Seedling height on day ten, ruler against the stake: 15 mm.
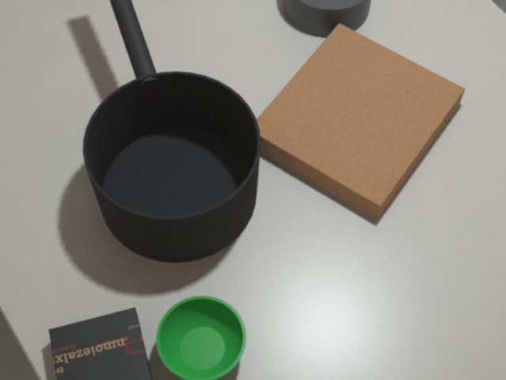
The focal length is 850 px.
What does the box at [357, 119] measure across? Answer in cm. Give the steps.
Depth: about 91.4 cm
Endpoints: (292, 78), (422, 155)
Span in the image = sqrt((422 - 292)^2 + (155 - 78)^2) = 151 px
Physical span = depth * span in the image / focal length = 91.4 * 151 / 850 = 16.2 cm
